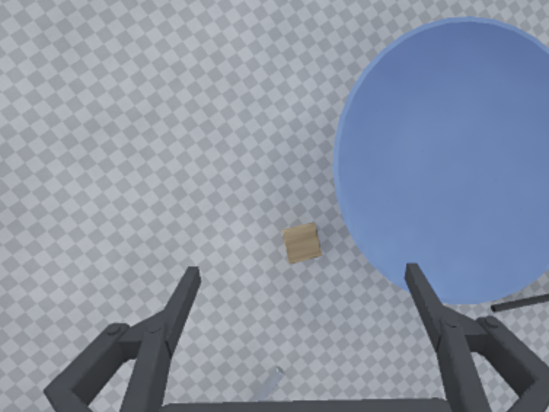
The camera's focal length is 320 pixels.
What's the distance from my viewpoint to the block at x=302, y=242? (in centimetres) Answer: about 21 centimetres
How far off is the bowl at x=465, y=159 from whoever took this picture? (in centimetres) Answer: about 21.7 centimetres
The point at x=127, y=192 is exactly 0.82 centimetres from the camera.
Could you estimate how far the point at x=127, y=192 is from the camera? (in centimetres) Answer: That 0.82 centimetres doesn't fit this picture. I'd estimate 21.2 centimetres.
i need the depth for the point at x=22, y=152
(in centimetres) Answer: about 20.6 centimetres
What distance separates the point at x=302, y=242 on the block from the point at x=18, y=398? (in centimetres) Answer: about 20.1 centimetres
